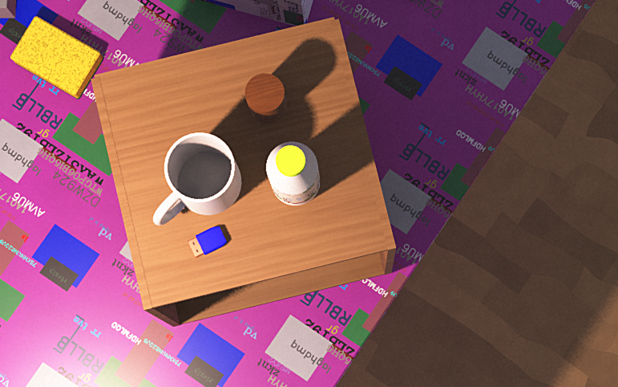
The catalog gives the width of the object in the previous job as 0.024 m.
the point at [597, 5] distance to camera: 3 m.
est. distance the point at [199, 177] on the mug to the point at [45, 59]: 0.4 m.
